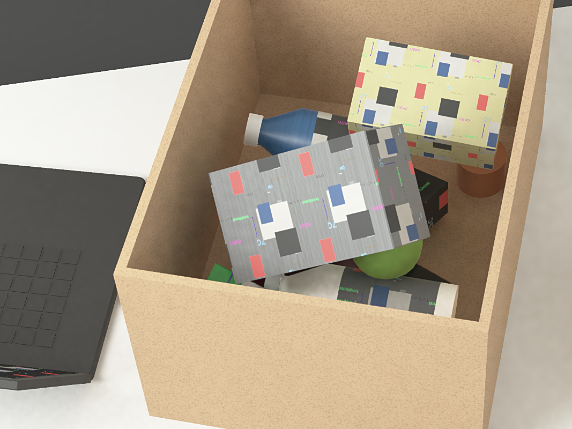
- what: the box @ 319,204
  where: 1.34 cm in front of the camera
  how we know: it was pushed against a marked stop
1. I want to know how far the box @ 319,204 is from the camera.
That 1.34 cm doesn't fit this picture. I'd estimate 1.34 m.
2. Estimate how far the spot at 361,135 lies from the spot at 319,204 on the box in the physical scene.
0.07 m
